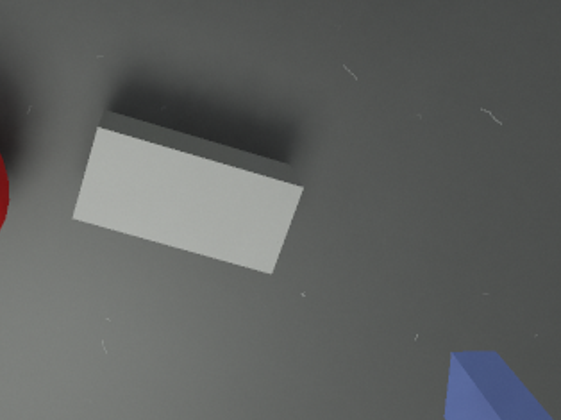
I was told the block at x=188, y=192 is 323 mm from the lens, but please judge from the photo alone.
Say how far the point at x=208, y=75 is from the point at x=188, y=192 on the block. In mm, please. 44 mm.
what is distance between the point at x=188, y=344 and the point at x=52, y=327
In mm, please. 52 mm.
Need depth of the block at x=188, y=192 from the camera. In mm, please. 249 mm.
